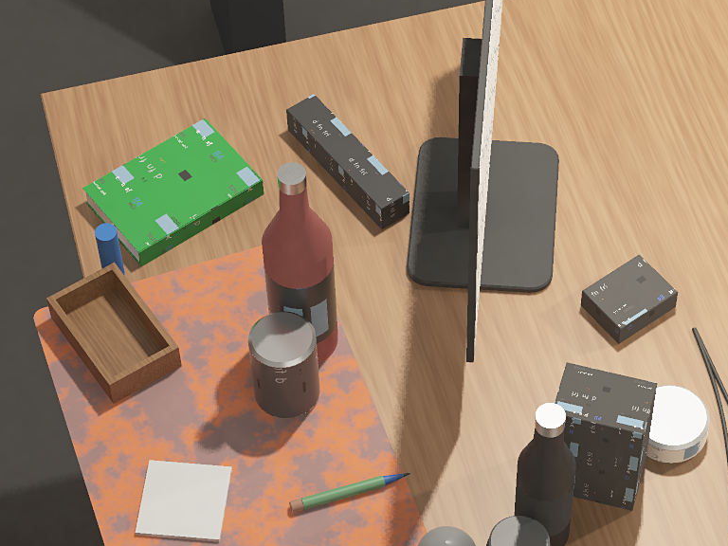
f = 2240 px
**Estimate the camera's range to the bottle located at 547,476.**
About 7.4 ft.

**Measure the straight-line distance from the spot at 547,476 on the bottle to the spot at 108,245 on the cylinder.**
About 2 ft.

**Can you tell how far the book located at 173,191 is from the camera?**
About 8.7 ft.

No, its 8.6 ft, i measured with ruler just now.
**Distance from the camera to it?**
8.6 ft.

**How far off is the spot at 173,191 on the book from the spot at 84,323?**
About 0.6 ft.

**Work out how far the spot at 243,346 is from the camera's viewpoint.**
About 8.3 ft.

